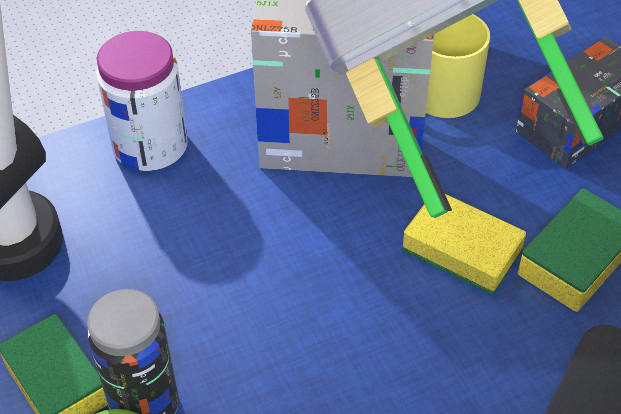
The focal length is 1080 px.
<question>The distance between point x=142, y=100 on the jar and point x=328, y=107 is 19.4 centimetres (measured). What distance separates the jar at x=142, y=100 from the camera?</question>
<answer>111.7 centimetres</answer>
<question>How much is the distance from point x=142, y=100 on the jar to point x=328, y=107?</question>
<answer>19.4 centimetres</answer>
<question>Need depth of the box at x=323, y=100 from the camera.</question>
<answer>111.9 centimetres</answer>
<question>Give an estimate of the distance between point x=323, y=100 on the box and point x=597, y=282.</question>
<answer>33.6 centimetres</answer>
